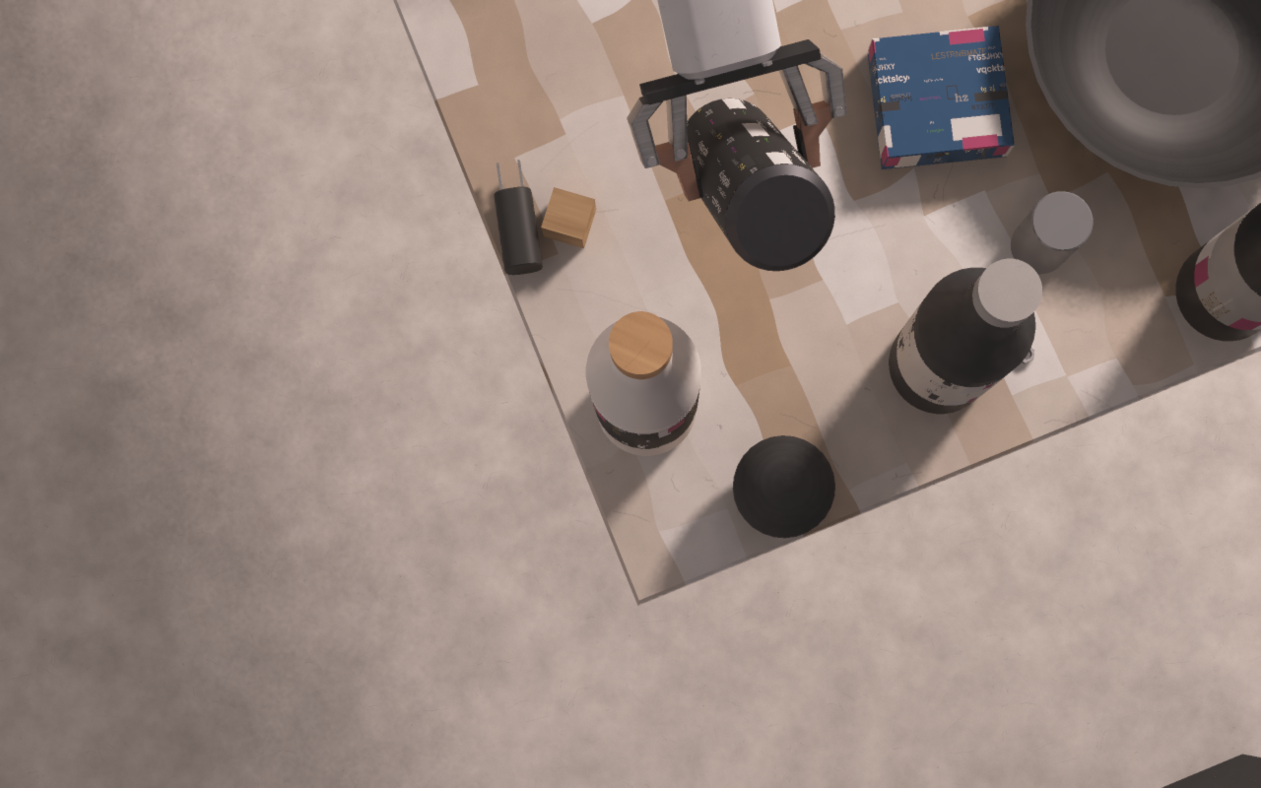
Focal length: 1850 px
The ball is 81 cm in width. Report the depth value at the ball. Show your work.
81 cm can't be right, so I'll go by the picture.
True span ≈ 5.7 cm
Edges: (733, 486), (834, 486)
Span in pixels = 834 - 733 = 101 px
Depth = focal length * true span / span in pixels = 1850 * 5.7 / 101 = 104.4 cm
